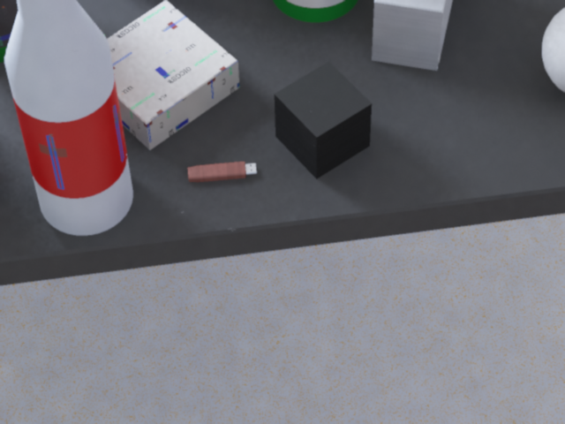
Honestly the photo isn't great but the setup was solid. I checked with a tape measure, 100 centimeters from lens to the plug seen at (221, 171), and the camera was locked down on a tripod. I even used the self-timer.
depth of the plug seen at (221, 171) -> 100 centimeters
